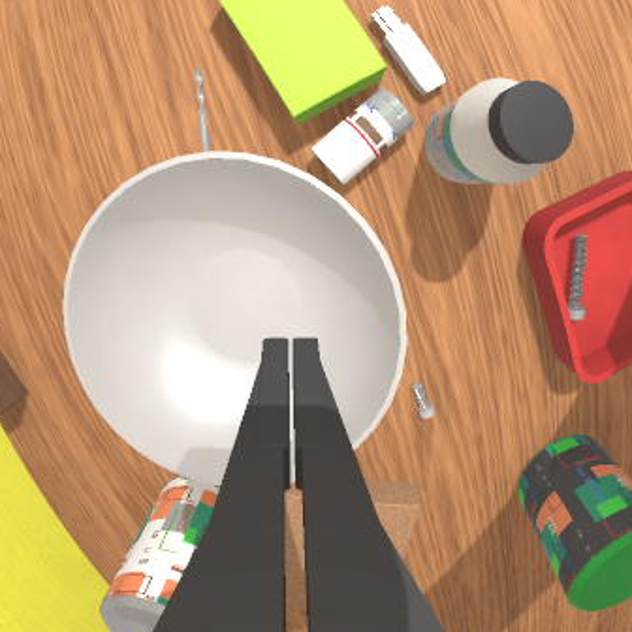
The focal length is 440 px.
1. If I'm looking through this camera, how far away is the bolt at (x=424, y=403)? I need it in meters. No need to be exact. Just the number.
0.26
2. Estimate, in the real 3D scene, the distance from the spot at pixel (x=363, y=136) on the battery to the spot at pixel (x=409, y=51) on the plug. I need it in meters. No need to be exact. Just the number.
0.06
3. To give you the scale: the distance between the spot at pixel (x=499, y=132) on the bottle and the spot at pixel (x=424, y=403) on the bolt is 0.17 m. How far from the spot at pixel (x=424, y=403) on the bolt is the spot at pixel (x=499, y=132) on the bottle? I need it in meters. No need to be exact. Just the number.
0.17
